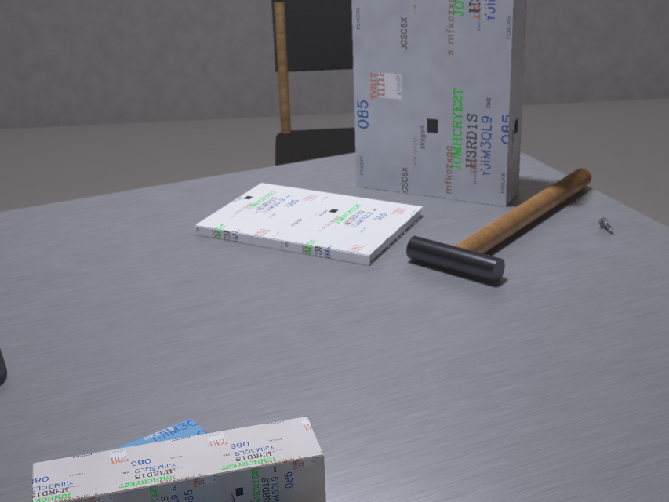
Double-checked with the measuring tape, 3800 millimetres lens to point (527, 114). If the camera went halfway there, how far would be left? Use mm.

1900 millimetres.

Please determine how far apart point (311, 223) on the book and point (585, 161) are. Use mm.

Around 2432 millimetres.

